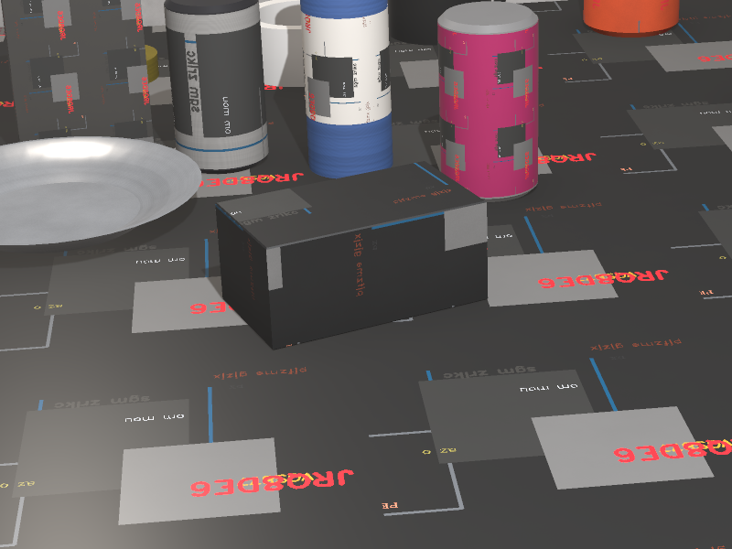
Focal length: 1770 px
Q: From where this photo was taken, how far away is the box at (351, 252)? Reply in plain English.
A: Seen from the camera, the box at (351, 252) lies at a depth of 994 millimetres.
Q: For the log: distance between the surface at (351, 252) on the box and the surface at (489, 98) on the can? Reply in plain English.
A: Going straight from the surface at (351, 252) on the box to the surface at (489, 98) on the can covers 209 millimetres.
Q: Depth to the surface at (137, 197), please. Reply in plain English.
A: The surface at (137, 197) sits 1209 millimetres from the camera.
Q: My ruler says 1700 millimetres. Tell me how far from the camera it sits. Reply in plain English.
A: Measured from the camera, the surface at (137, 197) is 1700 millimetres away.
